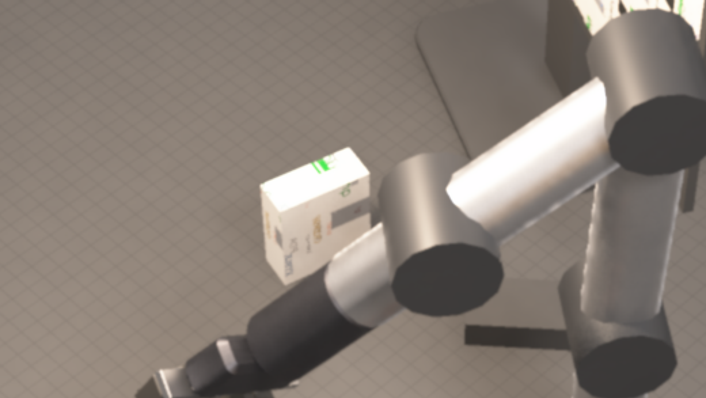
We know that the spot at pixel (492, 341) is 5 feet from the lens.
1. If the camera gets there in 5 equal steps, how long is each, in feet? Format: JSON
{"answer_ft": 1}
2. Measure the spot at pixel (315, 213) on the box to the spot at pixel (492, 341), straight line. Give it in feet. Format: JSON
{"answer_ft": 0.5}
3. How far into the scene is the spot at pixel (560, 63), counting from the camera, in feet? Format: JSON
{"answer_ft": 5.5}
